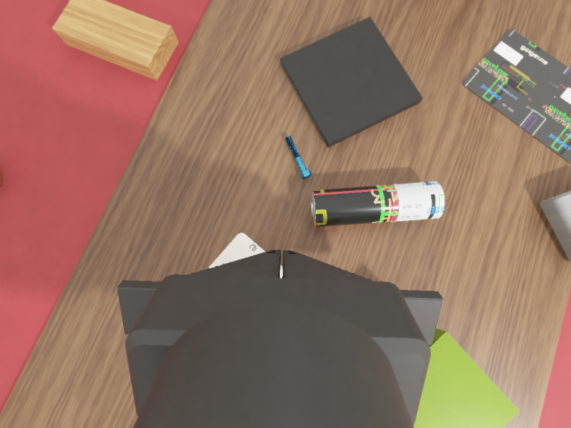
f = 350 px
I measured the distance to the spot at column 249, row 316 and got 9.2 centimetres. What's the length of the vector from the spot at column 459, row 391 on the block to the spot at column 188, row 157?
~20.7 centimetres
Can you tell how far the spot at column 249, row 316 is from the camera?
9.2 centimetres
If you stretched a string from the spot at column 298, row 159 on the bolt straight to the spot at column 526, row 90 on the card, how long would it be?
~16.8 centimetres
